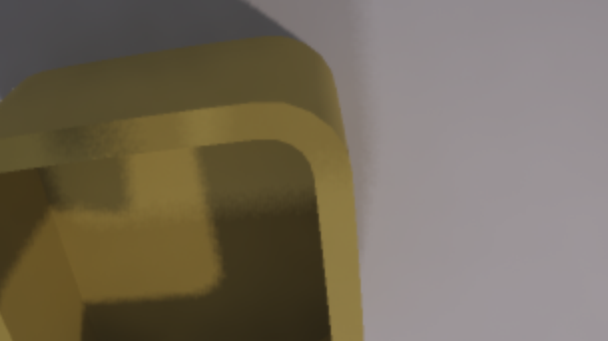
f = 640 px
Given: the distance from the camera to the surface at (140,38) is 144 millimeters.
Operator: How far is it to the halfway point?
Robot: 72 millimeters
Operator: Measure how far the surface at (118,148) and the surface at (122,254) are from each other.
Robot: roughly 67 millimeters
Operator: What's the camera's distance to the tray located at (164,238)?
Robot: roughly 165 millimeters
